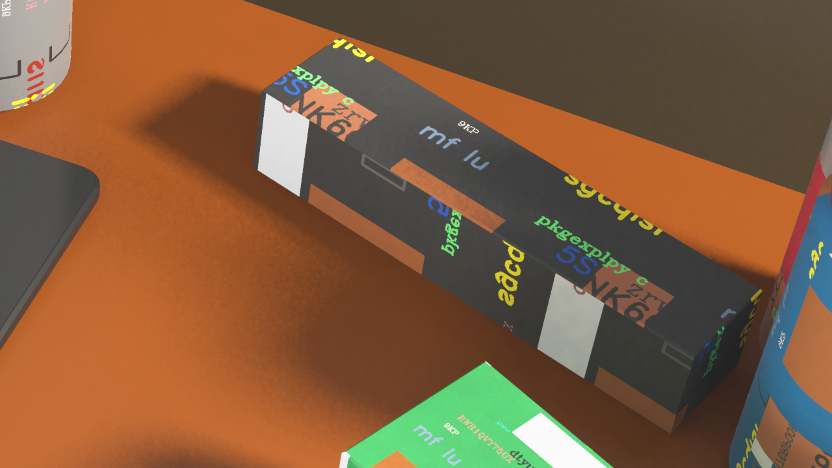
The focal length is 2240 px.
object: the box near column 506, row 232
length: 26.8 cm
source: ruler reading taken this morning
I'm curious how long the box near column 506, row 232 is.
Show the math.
True span = 26.8 cm (given)
There's nothing to calculate: the length is 26.8 cm.
